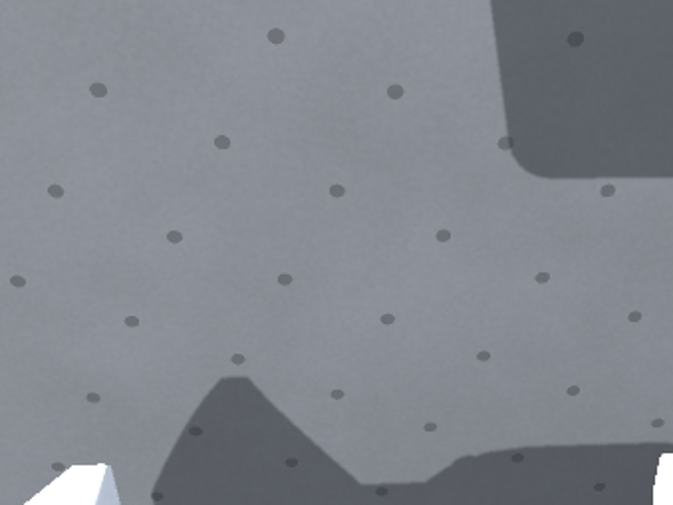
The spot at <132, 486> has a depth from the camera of 16.9 centimeters.
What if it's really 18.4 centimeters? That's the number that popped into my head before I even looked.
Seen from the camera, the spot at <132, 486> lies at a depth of 16.9 centimeters.
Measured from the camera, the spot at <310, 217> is 13.9 centimeters away.
